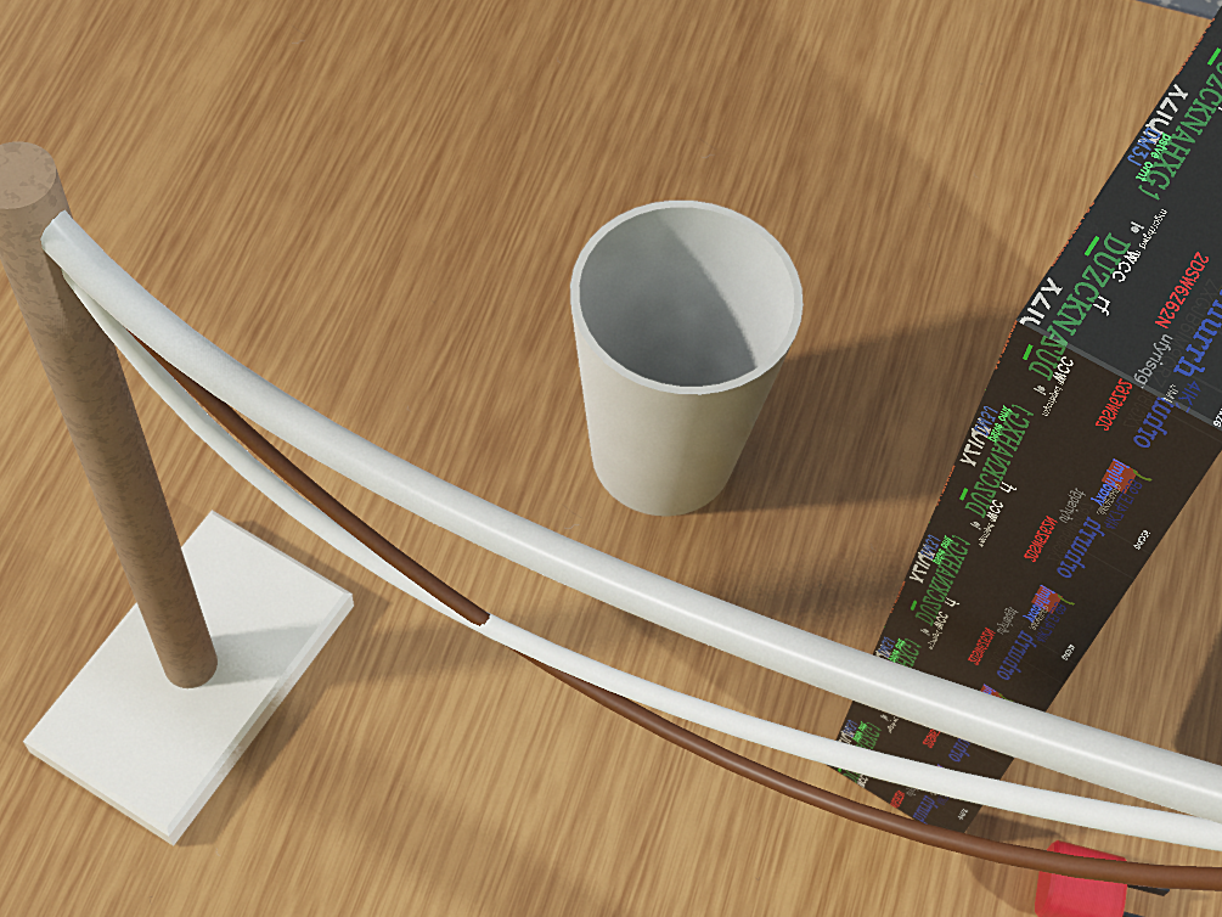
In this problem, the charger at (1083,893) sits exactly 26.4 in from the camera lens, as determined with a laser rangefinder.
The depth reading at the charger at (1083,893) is 26.4 in.
